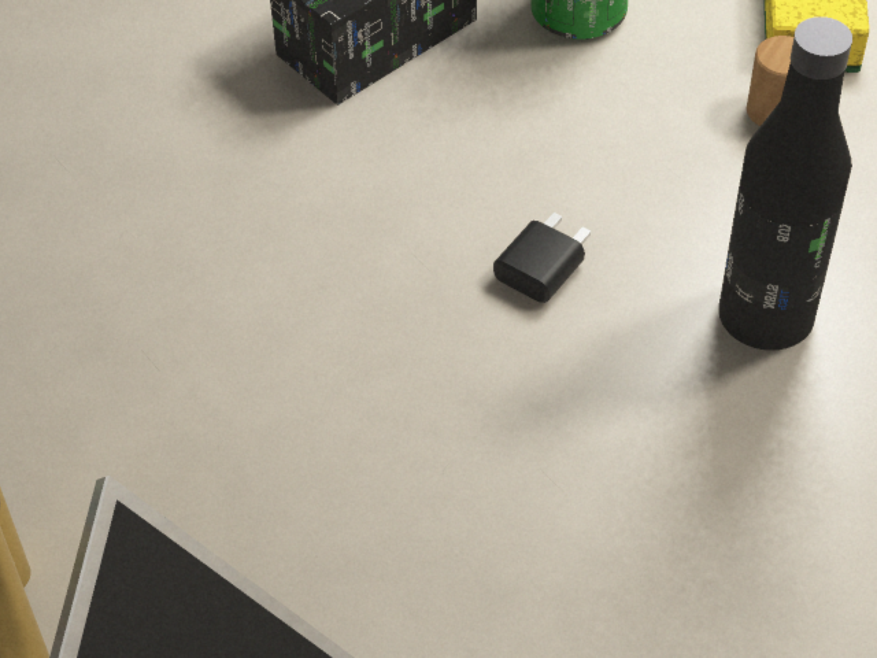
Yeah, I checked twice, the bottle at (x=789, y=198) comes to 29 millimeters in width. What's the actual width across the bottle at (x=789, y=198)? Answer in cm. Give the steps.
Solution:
Physical span = 2.9 cm (given)
So the width is 2.9 cm.
